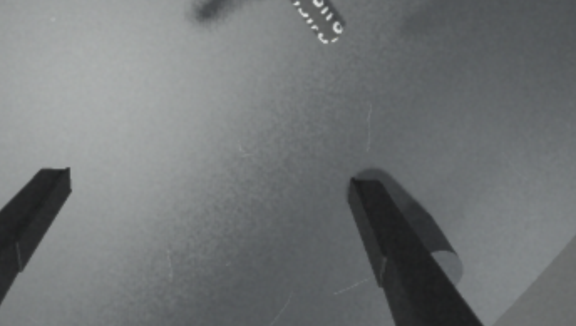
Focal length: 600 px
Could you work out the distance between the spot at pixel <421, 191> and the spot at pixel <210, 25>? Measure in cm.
12 centimetres

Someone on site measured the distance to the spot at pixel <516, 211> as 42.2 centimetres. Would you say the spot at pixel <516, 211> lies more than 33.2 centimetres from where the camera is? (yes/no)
yes

